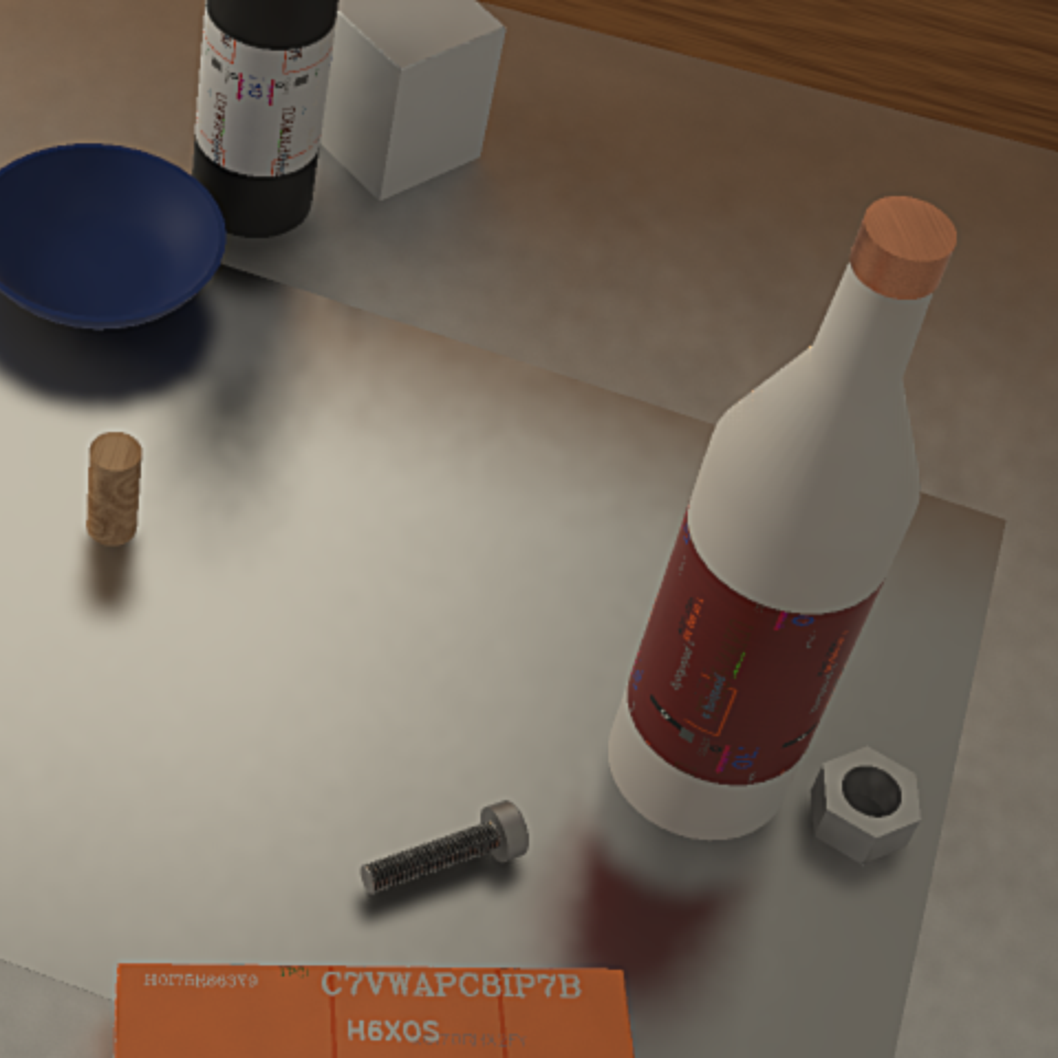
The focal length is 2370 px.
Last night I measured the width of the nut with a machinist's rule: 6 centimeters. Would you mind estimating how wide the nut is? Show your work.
Actual size ≈ 6.0 cm (given)
Answer: 6.0 cm
